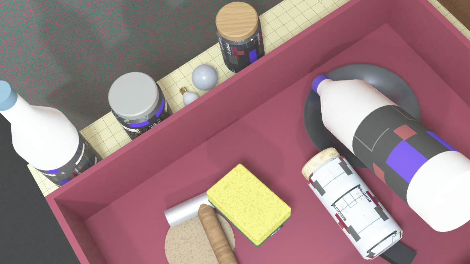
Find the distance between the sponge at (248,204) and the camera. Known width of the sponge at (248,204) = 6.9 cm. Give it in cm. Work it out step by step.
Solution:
True span = 6.9 cm, as given
Endpoints: (231, 222), (266, 186)
Apparent span = sqrt((266 - 231)^2 + (222 - 186)^2) = 50 px
Focal length: about 600 px
Depth = focal length * true span / apparent span = 600 * 6.9 / 50 = 82.8 cm
